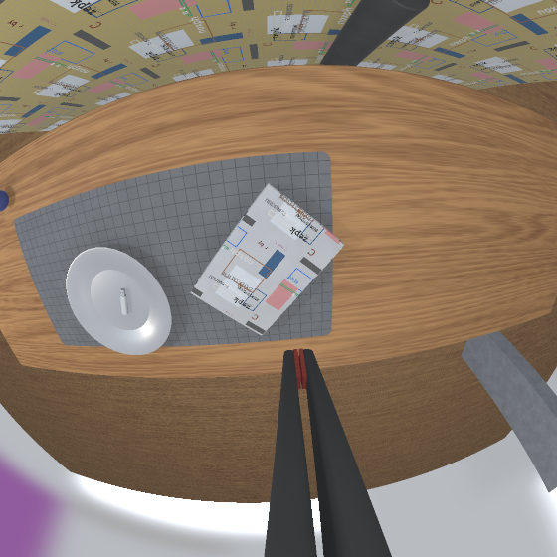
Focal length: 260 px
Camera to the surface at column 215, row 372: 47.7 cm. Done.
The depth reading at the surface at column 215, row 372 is 47.7 cm.
